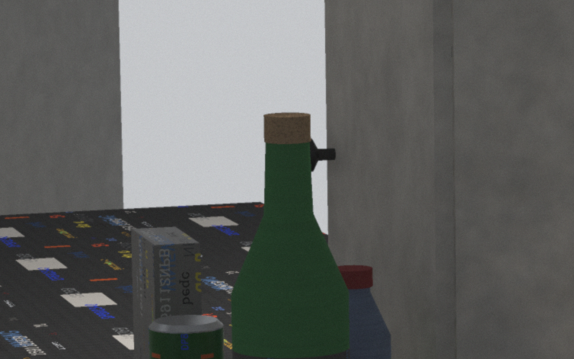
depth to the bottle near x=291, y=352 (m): 2.02
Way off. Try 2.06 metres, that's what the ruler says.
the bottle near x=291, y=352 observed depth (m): 2.06
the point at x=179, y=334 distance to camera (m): 2.28
